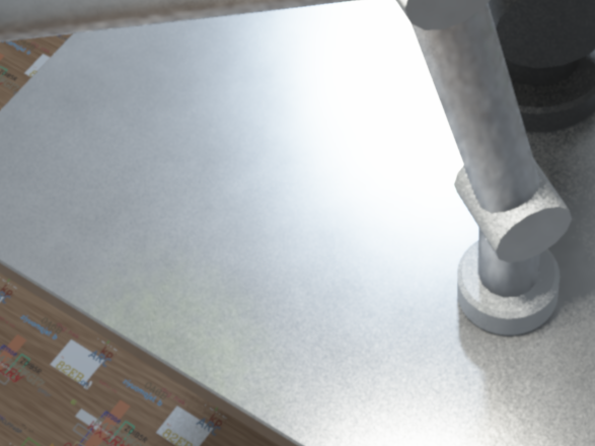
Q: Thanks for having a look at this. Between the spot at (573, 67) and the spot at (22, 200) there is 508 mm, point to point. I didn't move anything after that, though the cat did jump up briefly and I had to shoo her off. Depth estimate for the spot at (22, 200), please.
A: 1301 mm
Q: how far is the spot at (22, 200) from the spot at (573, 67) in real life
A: 508 mm
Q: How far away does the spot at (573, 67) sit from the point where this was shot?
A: 1268 mm
